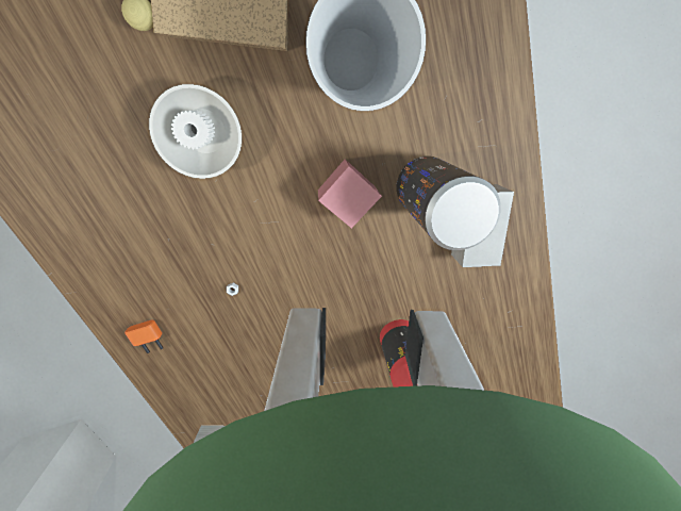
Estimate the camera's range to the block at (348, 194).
Around 14.2 inches
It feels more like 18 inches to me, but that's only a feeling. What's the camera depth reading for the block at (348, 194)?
Around 14.2 inches
